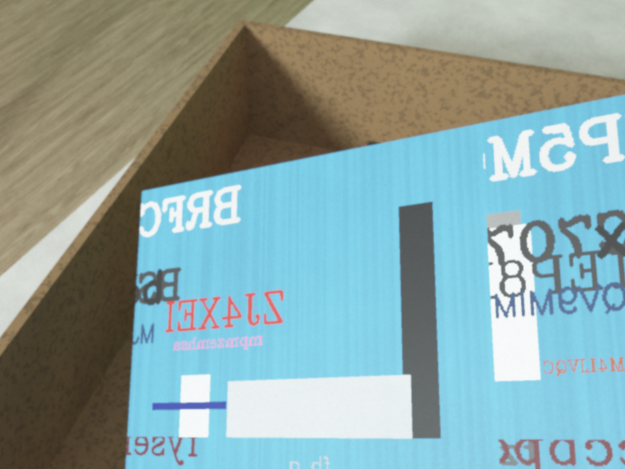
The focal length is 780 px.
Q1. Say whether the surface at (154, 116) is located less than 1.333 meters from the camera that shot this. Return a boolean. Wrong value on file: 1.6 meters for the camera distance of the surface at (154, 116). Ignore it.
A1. false

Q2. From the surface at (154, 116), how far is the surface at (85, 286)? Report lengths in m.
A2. 1.74 meters

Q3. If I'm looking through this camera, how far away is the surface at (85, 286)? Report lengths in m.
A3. 0.305 meters

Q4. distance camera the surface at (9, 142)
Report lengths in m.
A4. 1.895 meters

